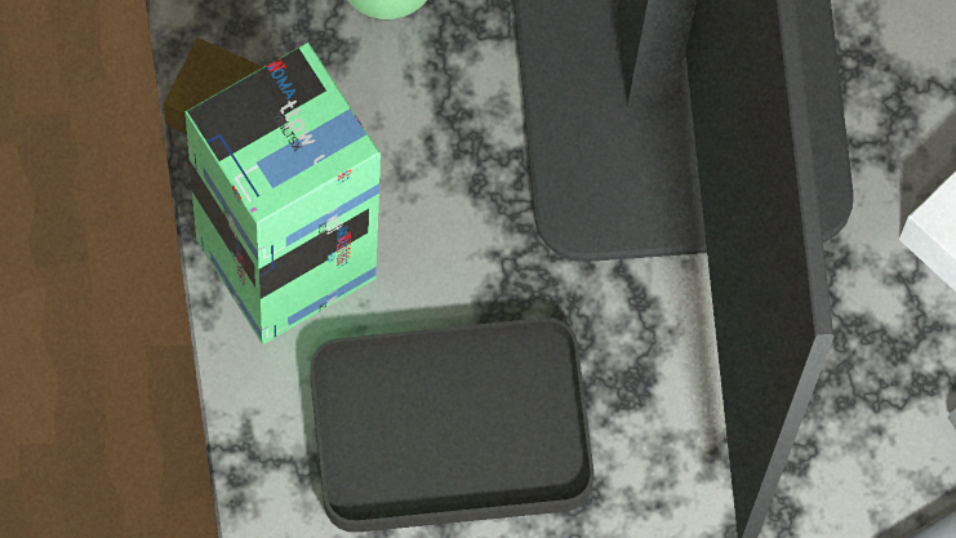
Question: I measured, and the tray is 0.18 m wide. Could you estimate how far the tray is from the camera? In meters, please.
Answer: ~2.89 m

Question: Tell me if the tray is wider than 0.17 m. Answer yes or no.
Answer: Yes

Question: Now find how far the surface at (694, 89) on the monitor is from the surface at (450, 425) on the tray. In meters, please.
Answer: ~0.28 m

